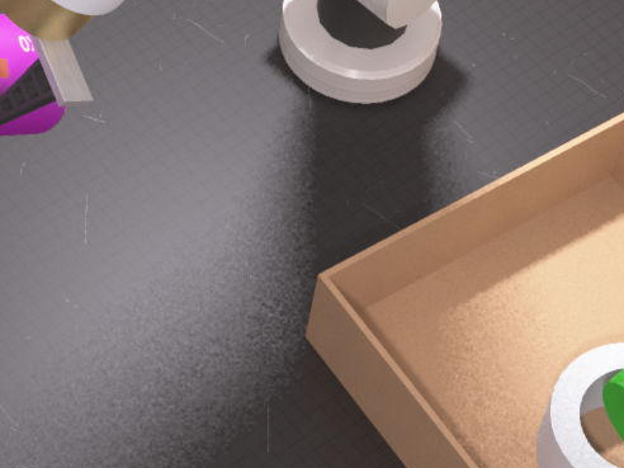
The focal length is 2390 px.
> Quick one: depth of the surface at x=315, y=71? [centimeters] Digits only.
165
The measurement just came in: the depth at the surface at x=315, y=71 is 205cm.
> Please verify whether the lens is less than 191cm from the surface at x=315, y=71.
Nope.
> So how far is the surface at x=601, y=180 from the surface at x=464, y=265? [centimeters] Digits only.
16
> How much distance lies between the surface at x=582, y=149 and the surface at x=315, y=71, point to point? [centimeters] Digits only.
24
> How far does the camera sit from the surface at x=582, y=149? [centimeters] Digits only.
197
